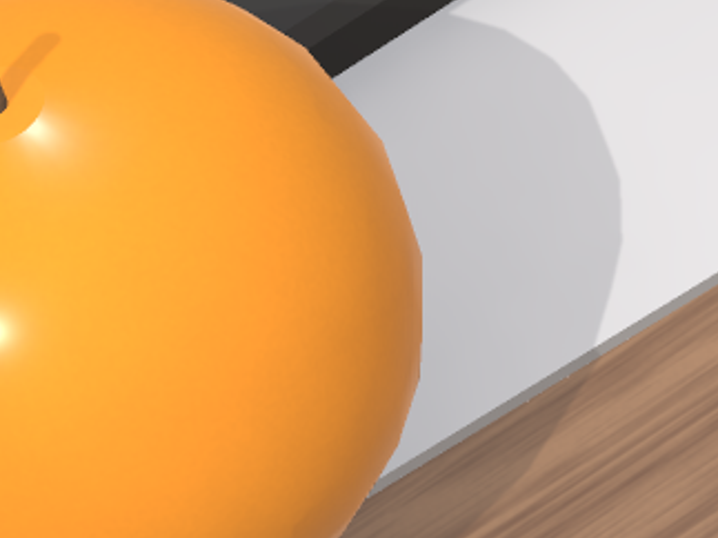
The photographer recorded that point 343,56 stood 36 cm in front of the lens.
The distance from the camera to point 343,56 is 36 cm.
